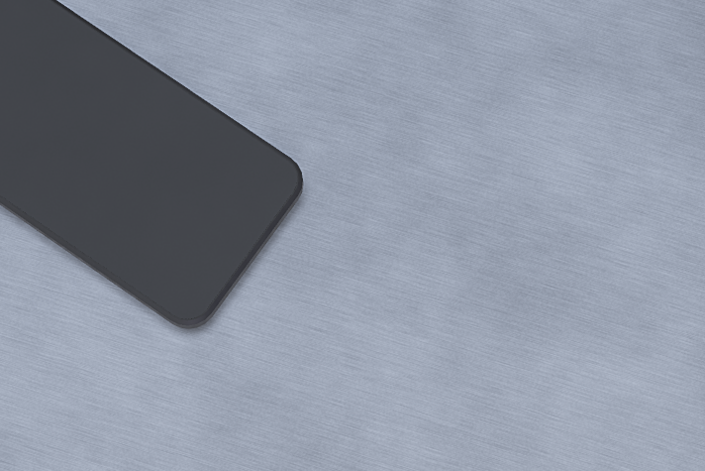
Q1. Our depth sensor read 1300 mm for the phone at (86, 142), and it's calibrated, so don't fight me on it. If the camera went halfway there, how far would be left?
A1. 650 mm

